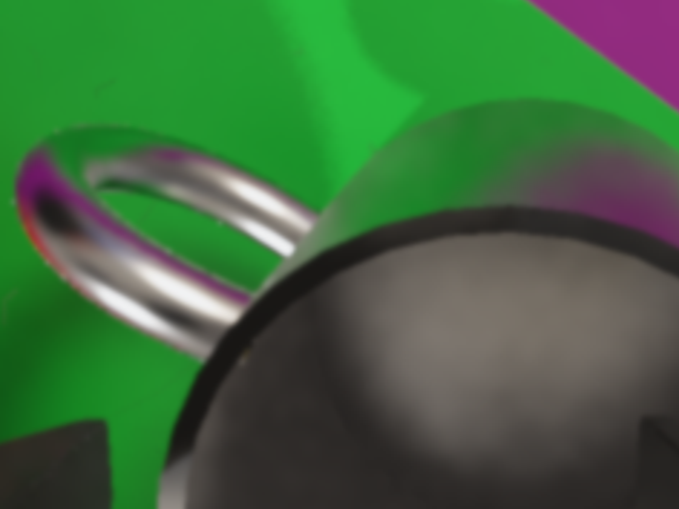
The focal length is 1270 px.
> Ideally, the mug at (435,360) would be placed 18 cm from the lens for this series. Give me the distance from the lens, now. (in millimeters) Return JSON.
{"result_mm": 217}
